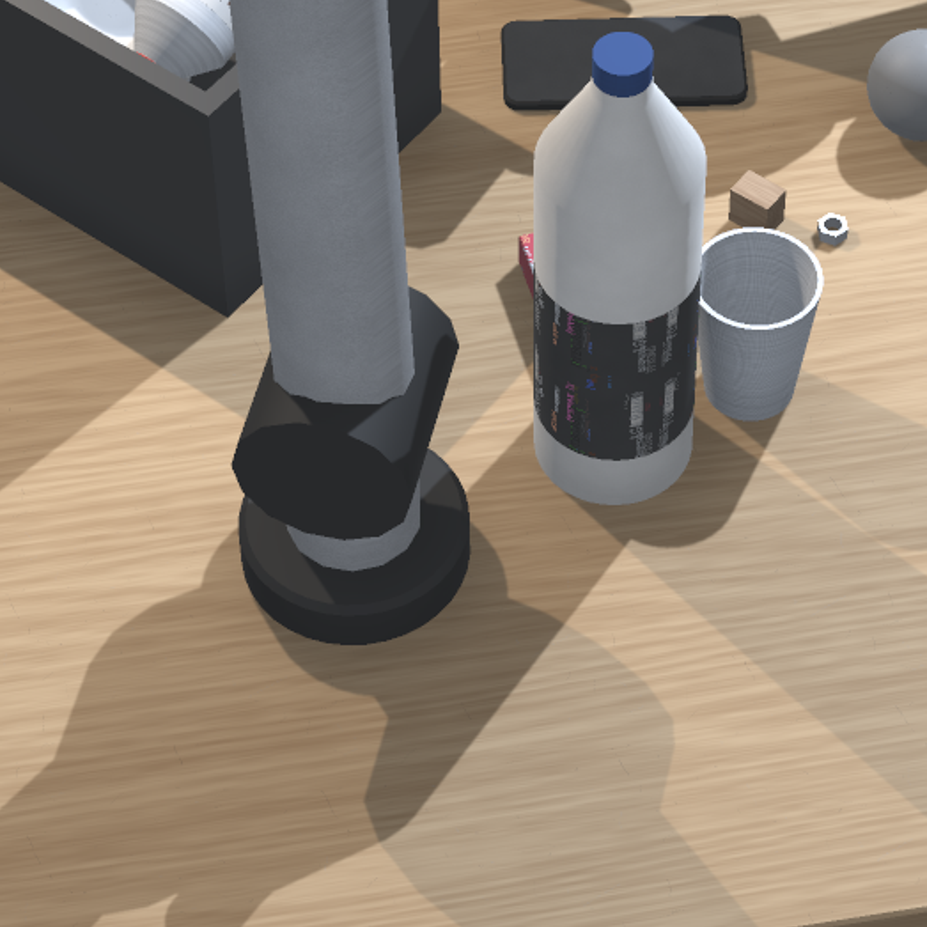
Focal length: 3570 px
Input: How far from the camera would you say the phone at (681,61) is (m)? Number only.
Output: 2.17
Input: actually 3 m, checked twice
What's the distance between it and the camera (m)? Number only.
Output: 3
